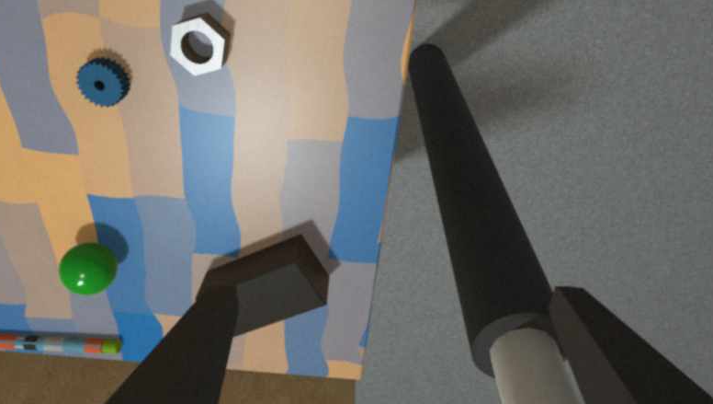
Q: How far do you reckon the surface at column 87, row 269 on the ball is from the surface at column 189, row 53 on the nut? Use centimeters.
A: Estimated: 19 cm.
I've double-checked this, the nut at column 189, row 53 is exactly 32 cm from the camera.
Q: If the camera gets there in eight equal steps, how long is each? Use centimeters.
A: That comes to 4 cm.
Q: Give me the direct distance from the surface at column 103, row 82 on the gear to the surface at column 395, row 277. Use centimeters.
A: Straight line: 128.5 cm.
